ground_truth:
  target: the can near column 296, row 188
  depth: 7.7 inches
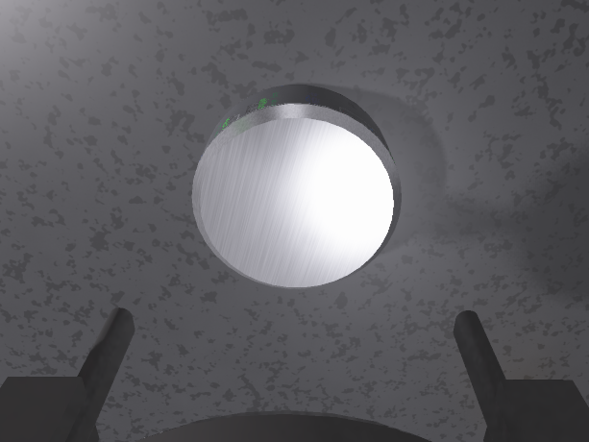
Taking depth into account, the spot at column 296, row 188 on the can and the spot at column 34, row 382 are 4.4 inches apart.
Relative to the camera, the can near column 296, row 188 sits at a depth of 7.7 inches.
